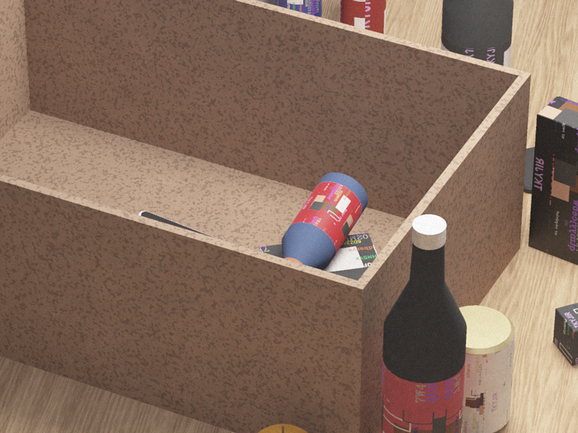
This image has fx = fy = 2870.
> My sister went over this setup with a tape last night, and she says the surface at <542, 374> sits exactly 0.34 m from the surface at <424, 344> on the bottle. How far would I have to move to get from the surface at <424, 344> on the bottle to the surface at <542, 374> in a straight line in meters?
It comes to 0.34m.
